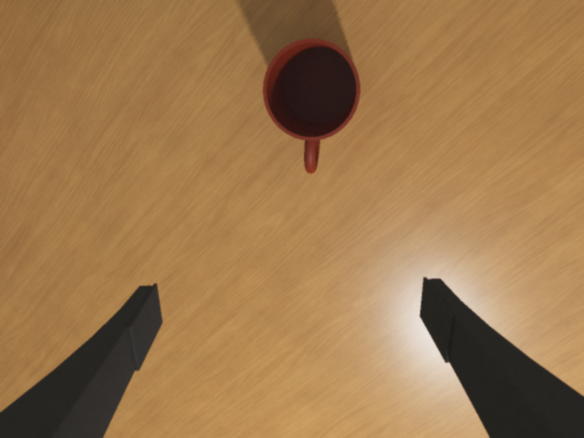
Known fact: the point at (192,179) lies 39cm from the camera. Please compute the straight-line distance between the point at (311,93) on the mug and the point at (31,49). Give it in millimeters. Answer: 257
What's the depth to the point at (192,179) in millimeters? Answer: 390
